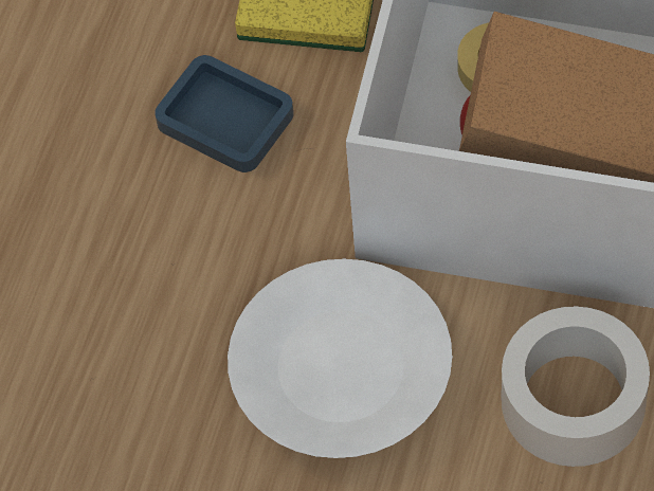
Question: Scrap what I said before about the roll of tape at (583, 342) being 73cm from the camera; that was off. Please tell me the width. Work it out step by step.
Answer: Distance ≈ 187.6 cm
Endpoints: (502, 386), (648, 386)
Apparent size = 648 − 502 = 146 px
Focal length ≈ 2530 px
Actual size = distance × apparent size ÷ focal length = 187.6 × 146 ÷ 2530 = 10.8 cm
